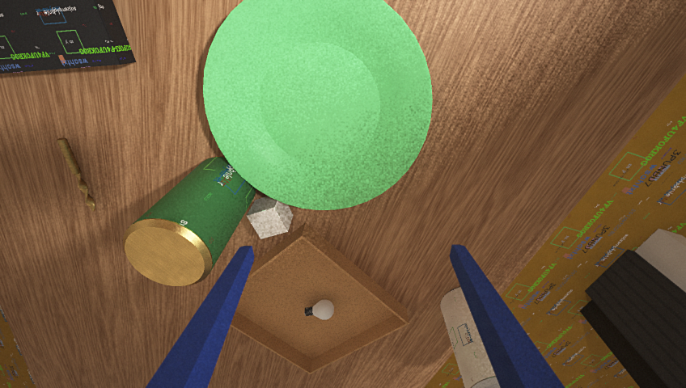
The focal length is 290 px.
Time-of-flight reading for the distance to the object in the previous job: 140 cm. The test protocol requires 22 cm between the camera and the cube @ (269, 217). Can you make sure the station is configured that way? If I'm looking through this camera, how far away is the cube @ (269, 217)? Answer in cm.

30.5 centimetres.

